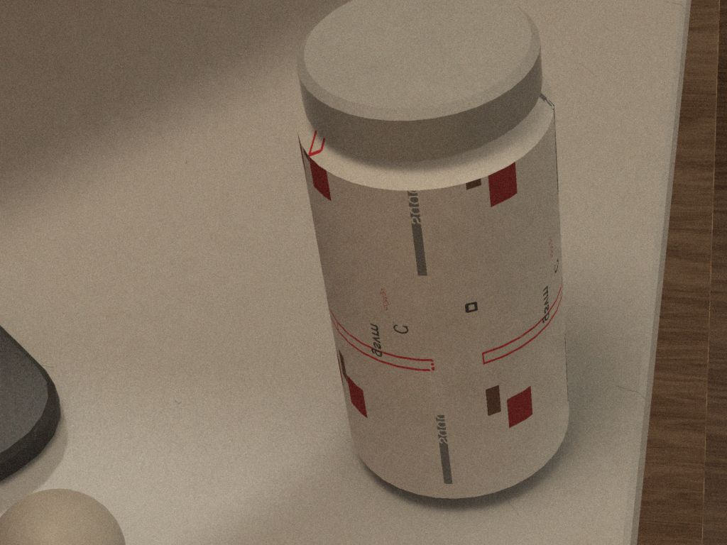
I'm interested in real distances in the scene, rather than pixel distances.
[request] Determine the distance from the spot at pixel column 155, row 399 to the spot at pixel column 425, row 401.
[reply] 111 mm
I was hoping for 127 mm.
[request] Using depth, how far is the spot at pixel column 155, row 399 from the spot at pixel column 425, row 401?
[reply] 111 mm
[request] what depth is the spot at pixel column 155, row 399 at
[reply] 489 mm
